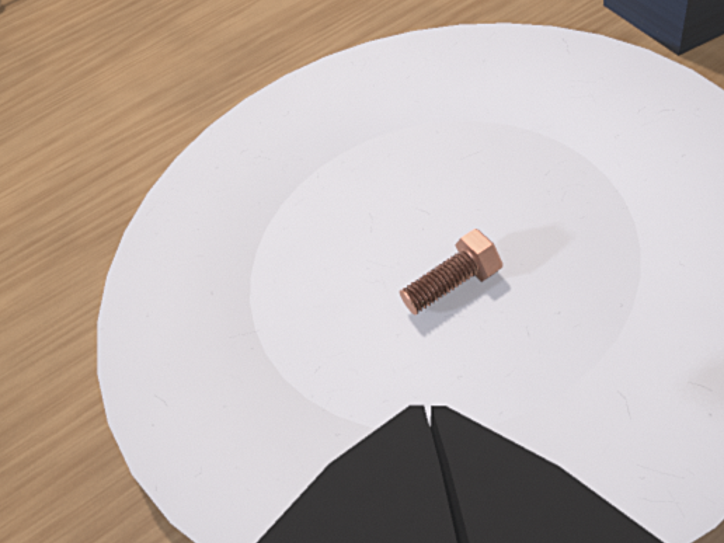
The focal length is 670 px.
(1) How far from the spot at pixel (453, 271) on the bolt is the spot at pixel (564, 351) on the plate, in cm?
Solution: 4.2 cm
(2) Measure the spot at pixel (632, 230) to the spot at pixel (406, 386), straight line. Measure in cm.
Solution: 9.3 cm
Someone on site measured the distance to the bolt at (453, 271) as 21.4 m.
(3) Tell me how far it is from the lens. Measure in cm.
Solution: 21.4 m can't be right. It looks like about 21.4 cm.
